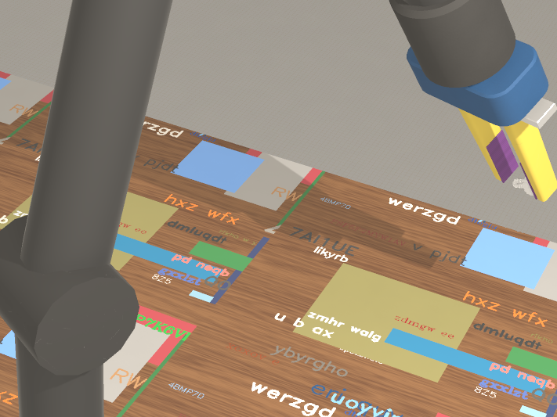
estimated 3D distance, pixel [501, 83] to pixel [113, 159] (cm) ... 24
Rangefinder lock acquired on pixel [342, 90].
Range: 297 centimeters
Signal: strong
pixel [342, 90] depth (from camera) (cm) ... 297
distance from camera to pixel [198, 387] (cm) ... 92
